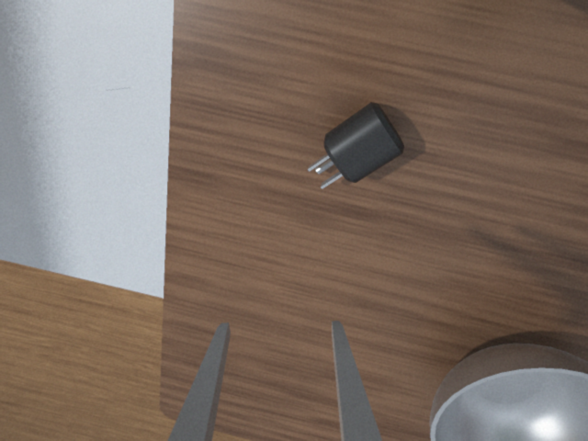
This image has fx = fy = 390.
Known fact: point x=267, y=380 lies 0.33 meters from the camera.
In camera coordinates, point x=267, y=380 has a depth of 0.33 meters.
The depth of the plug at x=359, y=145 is 0.2 meters.
